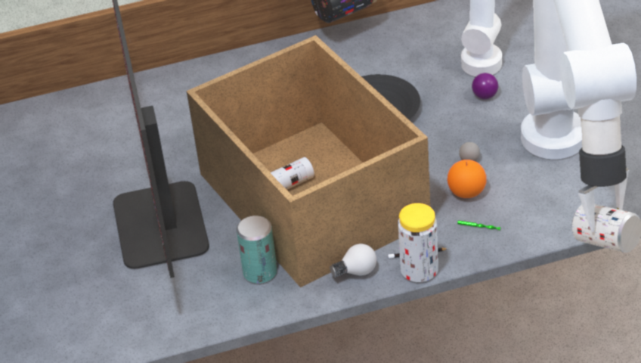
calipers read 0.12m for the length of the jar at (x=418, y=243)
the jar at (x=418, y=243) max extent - 0.12m
